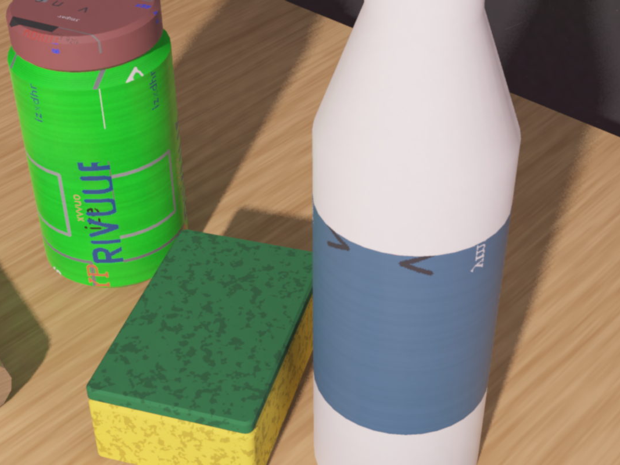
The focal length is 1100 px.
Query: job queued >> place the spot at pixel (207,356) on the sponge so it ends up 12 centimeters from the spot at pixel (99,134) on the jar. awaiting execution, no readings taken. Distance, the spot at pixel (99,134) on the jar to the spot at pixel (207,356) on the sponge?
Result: 9.7 centimeters
